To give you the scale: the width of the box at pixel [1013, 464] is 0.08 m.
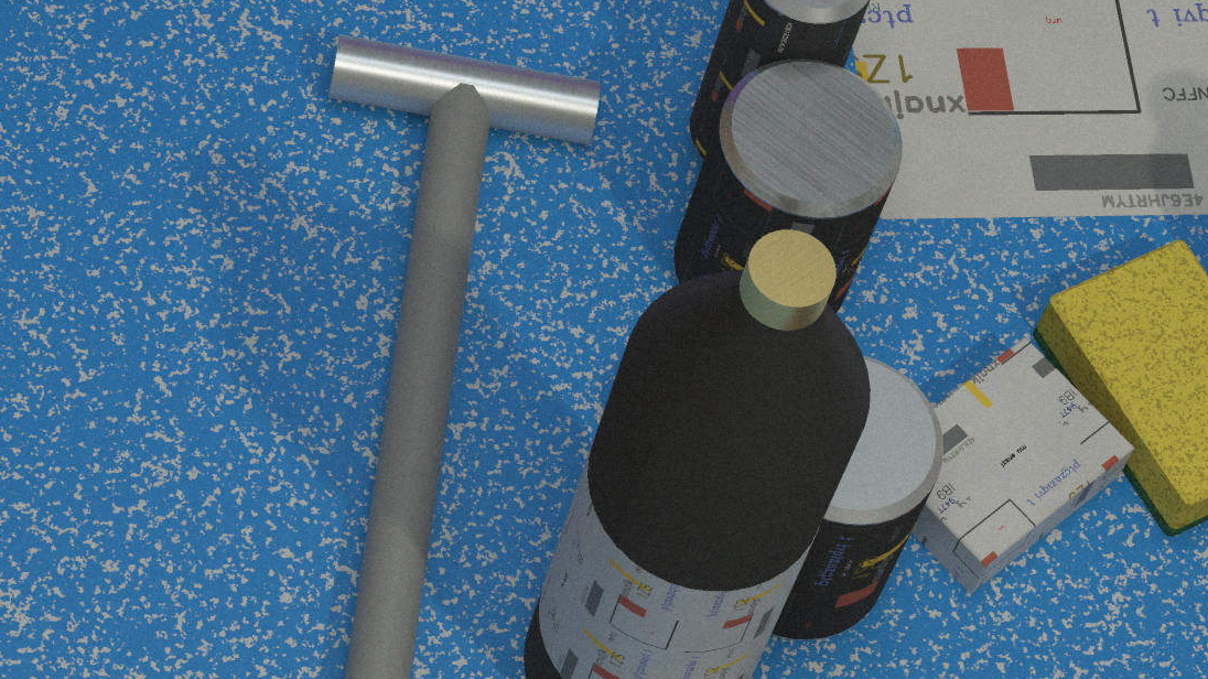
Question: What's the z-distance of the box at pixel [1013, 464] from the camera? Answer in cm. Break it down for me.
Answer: Physical size ≈ 8.0 cm (from the question)
Edge pixels: (911, 532), (1083, 395)
Size in pixels = √((1083 - 911)² + (532 - 395)²) = 220 px
Focal length ≈ 4490 px
Distance = focal length · physical size / size in pixels = 4490 · 8.0 / 220 = 163.3 cm
